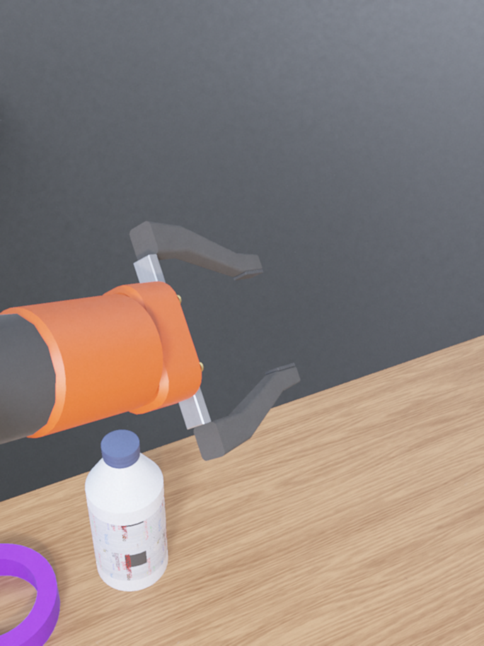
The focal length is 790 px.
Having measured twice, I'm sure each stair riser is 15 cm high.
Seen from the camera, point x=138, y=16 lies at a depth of 407.6 cm.
